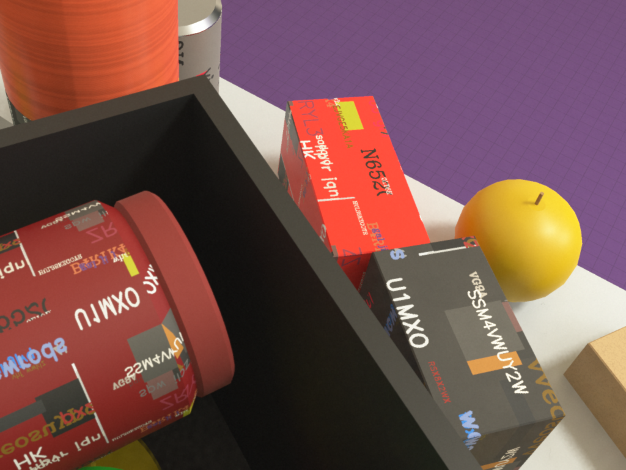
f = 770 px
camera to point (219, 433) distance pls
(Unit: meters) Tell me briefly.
0.451 m or so.

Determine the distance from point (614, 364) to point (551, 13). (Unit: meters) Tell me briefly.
Approximately 1.803 m.

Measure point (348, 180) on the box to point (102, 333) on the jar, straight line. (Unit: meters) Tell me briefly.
roughly 0.273 m

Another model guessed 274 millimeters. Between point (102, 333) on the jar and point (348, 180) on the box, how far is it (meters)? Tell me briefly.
Roughly 0.273 m.

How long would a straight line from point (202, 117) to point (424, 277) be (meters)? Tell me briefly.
It comes to 0.188 m.

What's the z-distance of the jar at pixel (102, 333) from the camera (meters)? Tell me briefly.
0.241 m.

